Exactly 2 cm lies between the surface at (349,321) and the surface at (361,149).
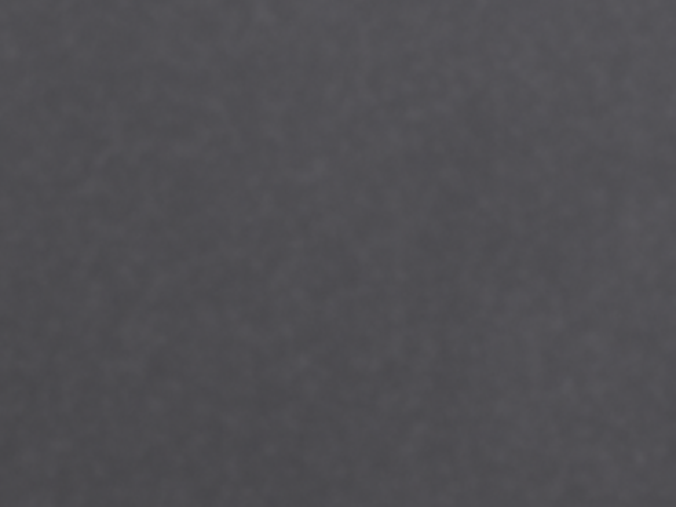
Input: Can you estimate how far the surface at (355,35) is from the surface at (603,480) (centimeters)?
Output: 9.2
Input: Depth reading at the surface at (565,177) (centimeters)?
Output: 55.6
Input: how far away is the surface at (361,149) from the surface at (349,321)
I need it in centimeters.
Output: 2
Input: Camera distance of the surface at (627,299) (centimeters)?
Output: 57.5
